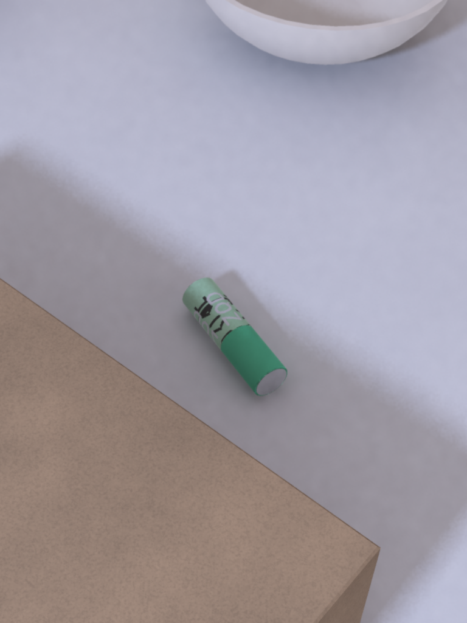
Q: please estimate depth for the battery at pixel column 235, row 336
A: 421 mm.
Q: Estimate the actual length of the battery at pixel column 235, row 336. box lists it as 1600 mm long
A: That 1600 mm doesn't fit this picture. I'd estimate 51 mm.
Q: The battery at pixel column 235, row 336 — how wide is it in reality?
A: 14 mm.
